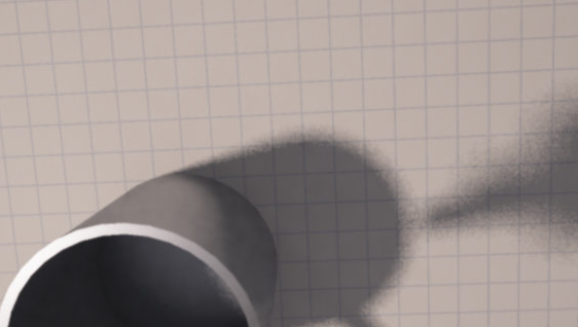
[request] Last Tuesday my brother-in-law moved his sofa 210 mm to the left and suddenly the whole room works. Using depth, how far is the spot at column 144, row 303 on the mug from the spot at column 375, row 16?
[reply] 150 mm
